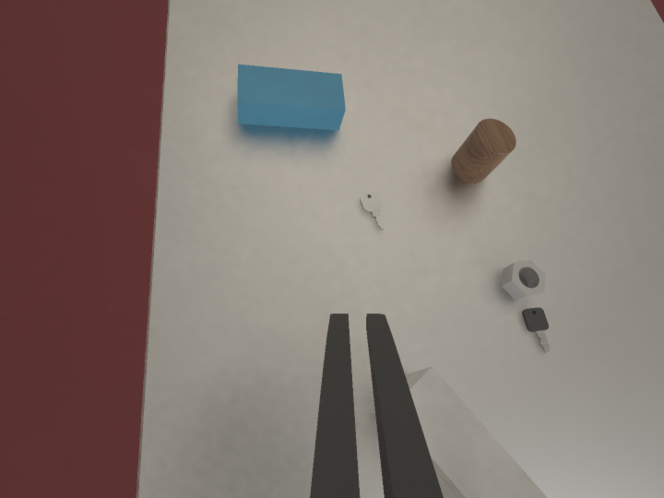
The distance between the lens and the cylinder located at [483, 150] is 37.3 centimetres.
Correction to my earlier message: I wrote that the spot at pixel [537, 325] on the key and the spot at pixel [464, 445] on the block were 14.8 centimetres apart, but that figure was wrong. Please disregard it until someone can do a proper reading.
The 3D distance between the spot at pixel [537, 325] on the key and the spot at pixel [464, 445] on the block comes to 14.9 centimetres.
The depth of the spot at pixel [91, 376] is 86.3 centimetres.
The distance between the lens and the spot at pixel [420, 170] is 41 centimetres.
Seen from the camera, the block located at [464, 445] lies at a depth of 26.9 centimetres.
